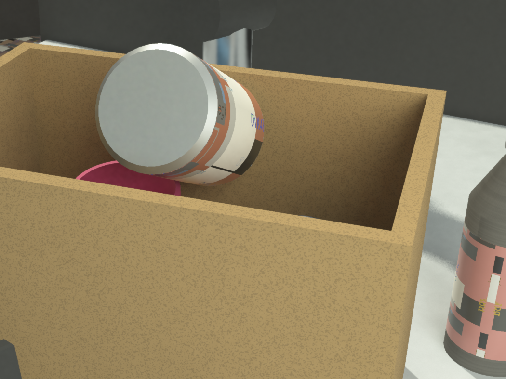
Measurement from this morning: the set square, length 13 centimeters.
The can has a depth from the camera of 48 centimeters.
